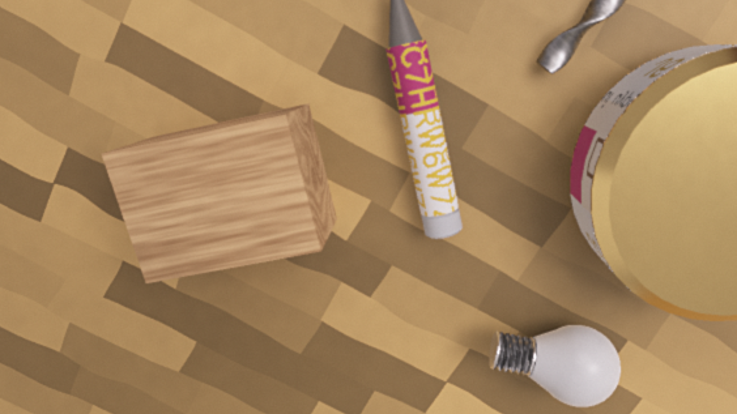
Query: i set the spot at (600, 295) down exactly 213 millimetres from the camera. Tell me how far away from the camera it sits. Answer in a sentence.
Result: The spot at (600, 295) sits 213 millimetres from the camera.
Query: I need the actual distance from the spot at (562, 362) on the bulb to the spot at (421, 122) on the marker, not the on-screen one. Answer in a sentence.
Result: The vector from the spot at (562, 362) on the bulb to the spot at (421, 122) on the marker has a length of 95 millimetres.
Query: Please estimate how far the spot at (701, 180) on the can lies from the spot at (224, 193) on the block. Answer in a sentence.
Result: In the real scene, the spot at (701, 180) on the can and the spot at (224, 193) on the block are separated by 142 millimetres, point to point.
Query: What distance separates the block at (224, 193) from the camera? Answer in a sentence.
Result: The distance from the camera to the block at (224, 193) is 178 millimetres.
